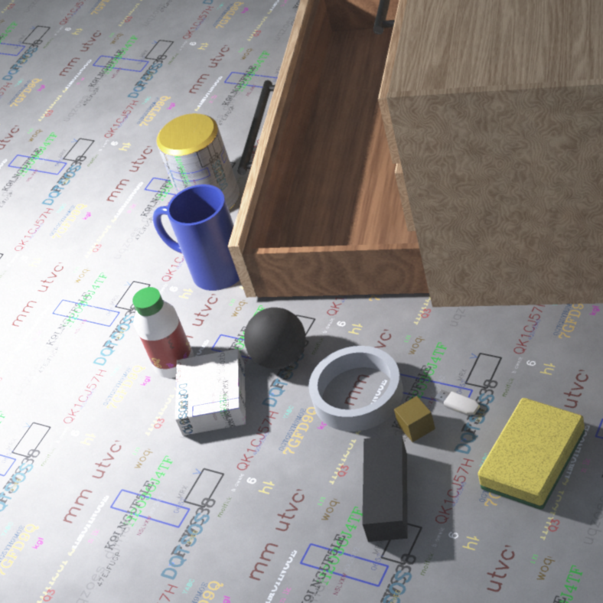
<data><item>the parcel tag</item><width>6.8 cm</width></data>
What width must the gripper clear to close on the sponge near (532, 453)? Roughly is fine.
about 7 cm
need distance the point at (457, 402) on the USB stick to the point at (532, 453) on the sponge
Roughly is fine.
about 11 cm
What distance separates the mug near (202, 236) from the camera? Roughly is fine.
about 150 cm
